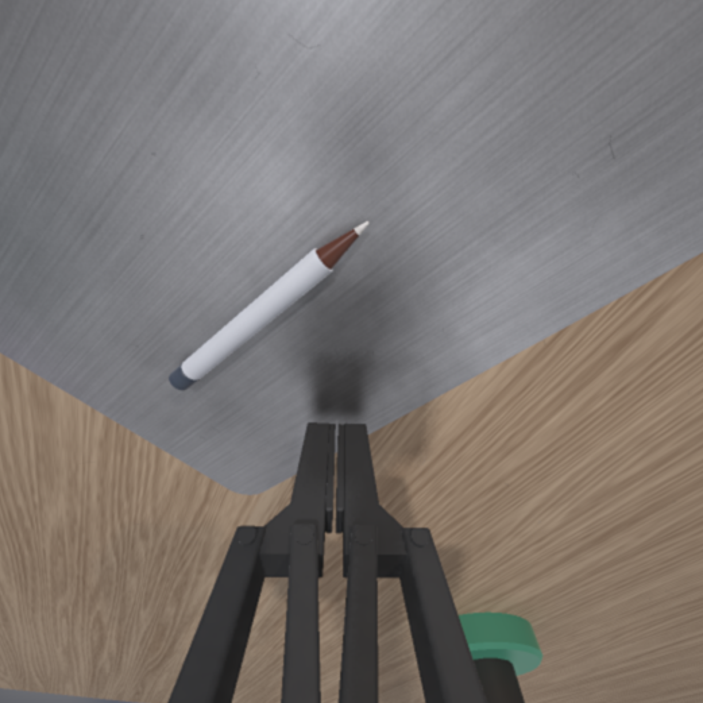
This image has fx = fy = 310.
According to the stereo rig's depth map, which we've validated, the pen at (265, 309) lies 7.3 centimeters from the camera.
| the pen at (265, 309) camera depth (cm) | 7.3 |
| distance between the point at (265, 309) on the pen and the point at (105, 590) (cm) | 21.2 |
